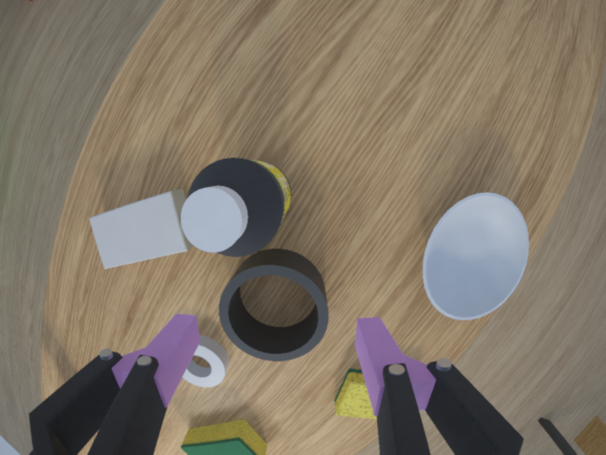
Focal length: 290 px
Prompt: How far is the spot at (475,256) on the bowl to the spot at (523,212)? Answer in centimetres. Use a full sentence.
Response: A string stretched from the spot at (475,256) on the bowl to the spot at (523,212) would measure 8 centimeters.

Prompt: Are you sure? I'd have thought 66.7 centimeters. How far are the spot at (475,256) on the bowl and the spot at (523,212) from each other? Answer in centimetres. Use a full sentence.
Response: The spot at (475,256) on the bowl and the spot at (523,212) are 8 centimeters apart.

